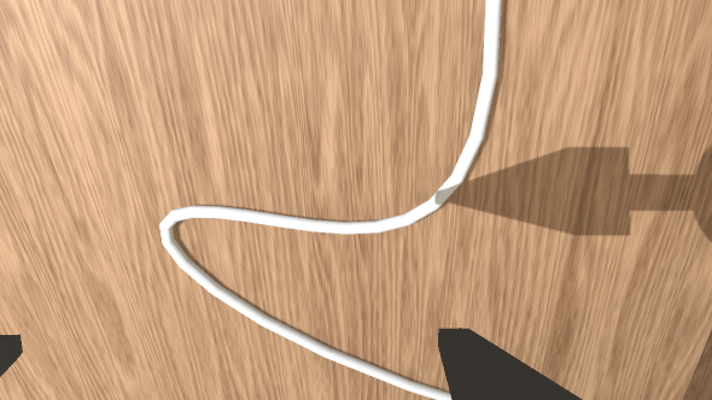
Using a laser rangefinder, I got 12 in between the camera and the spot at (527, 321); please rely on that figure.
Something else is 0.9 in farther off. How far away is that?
12.9 in
